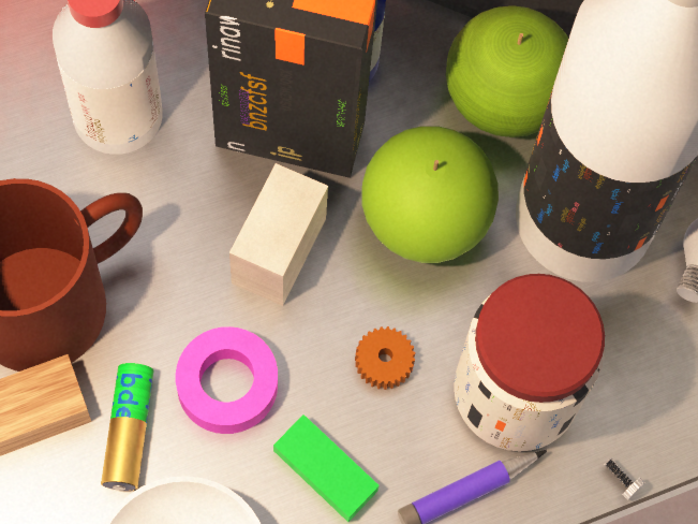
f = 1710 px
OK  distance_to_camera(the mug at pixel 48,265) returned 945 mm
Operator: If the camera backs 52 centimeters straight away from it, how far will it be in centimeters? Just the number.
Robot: 146.5
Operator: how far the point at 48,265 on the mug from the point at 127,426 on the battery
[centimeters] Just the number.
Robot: 10.8
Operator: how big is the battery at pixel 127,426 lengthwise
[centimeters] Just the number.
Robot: 6.6
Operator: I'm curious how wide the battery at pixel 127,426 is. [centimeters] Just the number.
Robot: 1.8
